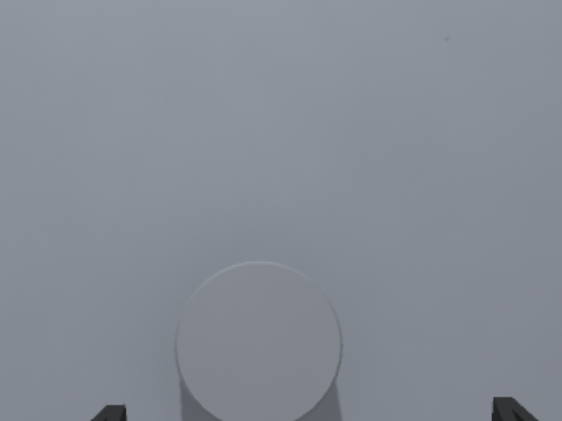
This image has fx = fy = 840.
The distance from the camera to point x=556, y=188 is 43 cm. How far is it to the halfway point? 21.5 cm
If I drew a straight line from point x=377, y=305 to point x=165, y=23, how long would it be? around 17.8 cm
